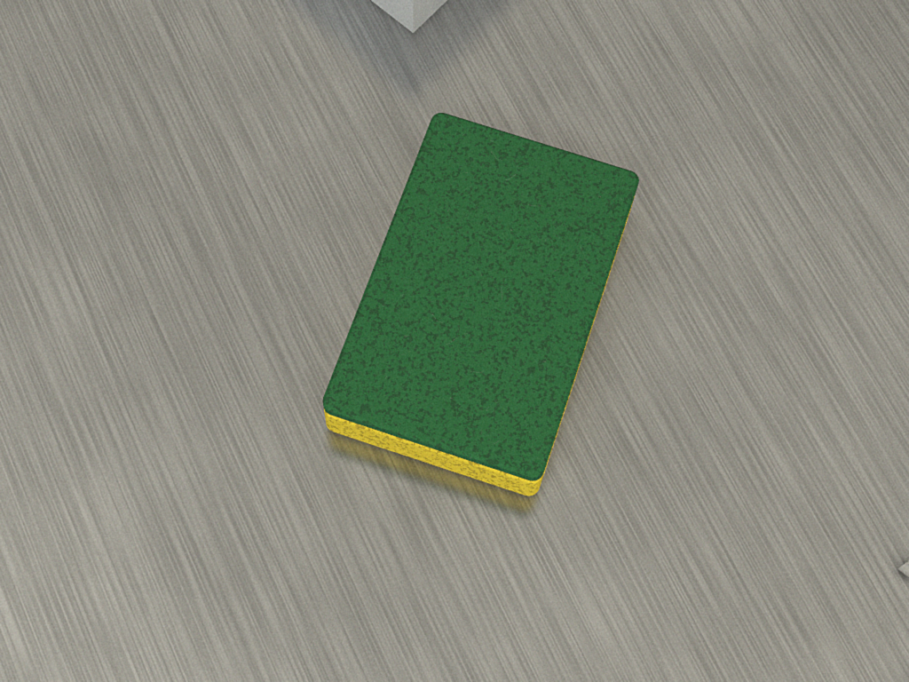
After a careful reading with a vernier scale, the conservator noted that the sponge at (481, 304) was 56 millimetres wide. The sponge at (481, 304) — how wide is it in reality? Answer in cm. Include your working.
True size = 5.6 cm (as stated)
So the width is 5.6 cm.
